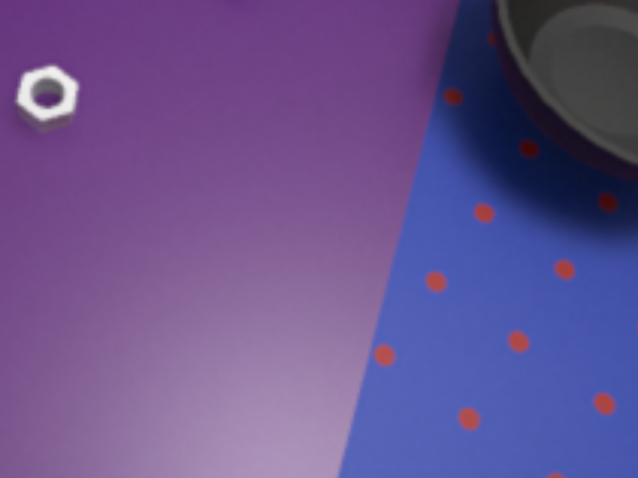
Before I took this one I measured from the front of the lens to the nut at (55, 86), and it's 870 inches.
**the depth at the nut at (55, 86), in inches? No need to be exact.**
It looks closer to 14 inches, so I'd double-check that 870 inches.

